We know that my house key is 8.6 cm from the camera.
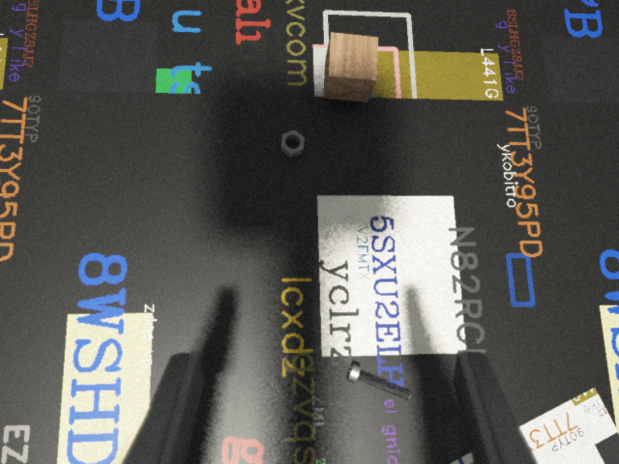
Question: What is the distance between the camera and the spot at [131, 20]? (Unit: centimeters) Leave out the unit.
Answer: 27.4

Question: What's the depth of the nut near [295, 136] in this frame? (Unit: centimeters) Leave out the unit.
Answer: 26.4

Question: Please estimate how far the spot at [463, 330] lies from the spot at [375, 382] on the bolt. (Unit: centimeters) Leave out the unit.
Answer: 4.5

